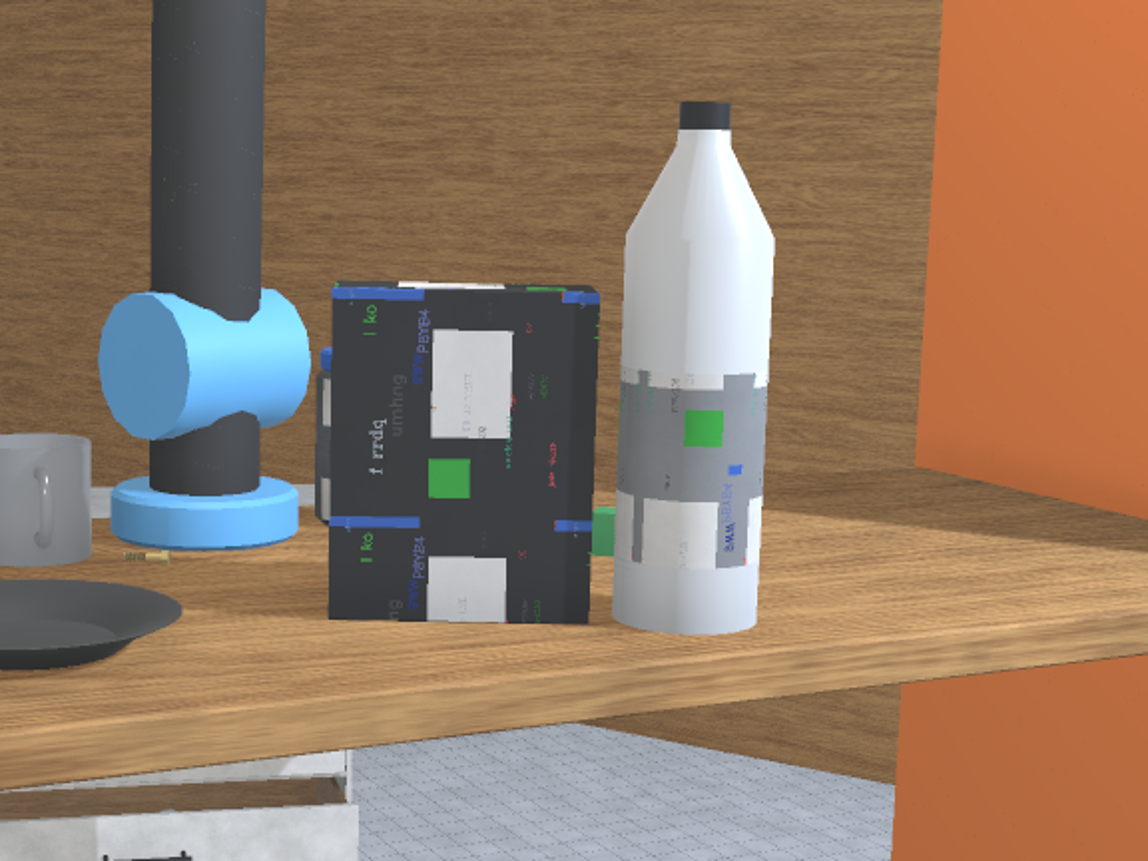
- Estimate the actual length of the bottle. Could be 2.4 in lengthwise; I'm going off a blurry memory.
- Roughly 12.2 in
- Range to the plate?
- Roughly 45.8 in
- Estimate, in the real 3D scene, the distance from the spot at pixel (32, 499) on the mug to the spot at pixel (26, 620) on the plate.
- Roughly 6.9 in
